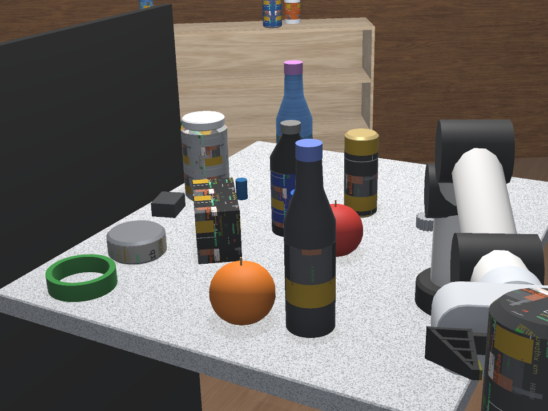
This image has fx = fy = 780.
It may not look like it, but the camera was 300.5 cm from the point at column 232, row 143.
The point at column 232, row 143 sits 300.5 cm from the camera.
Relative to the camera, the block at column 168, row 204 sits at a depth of 125.1 cm.
